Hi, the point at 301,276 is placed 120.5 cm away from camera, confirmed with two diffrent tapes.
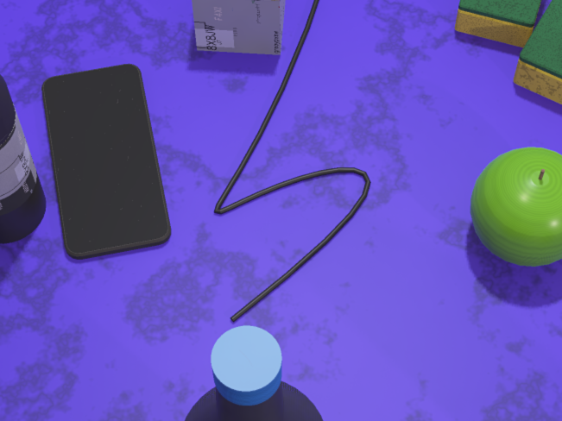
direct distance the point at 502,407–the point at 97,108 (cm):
50.4
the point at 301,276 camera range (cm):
120.5
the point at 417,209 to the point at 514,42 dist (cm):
22.6
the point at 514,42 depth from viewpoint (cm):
132.9
